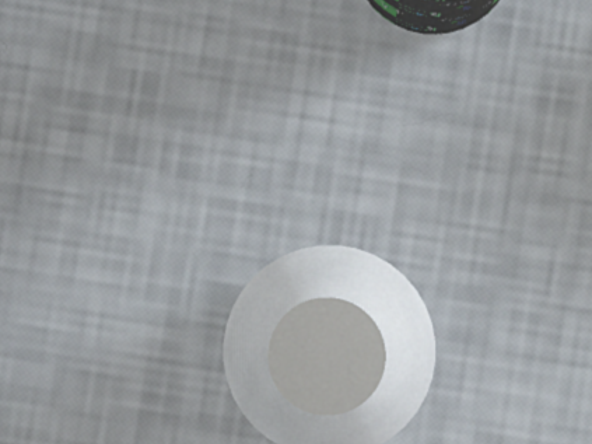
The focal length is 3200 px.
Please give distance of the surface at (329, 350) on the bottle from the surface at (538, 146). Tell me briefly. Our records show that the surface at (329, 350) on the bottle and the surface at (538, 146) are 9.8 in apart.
No need to estimate: it's 9.8 in.
